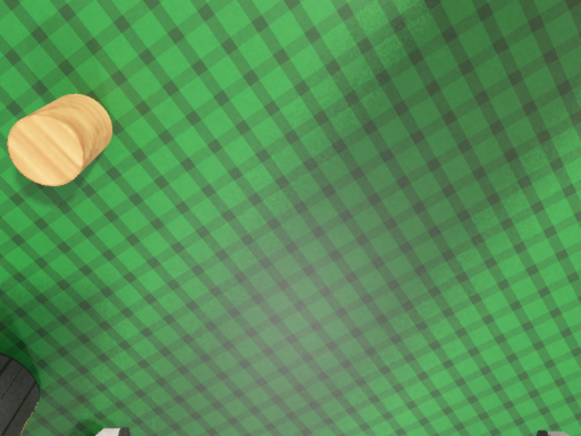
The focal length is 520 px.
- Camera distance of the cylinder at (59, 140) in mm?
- It's roughly 194 mm from the lens.
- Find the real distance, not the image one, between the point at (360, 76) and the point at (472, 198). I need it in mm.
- Estimated: 79 mm.
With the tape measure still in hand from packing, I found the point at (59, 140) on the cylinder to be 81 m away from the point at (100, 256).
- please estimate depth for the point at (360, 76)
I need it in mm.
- Roughly 220 mm.
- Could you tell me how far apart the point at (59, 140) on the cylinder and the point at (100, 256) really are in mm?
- It looks closer to 81 mm, so I'd double-check that 81 m.
